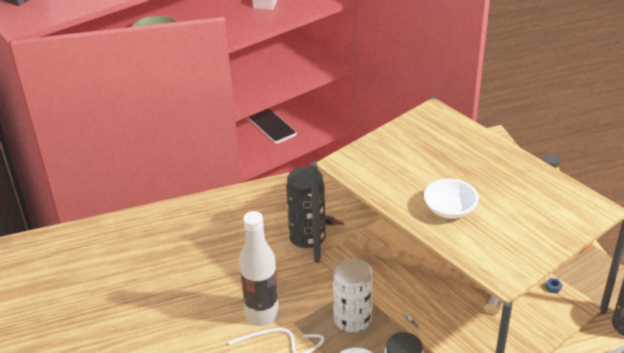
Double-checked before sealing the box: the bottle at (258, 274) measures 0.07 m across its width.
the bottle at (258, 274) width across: 0.07 m
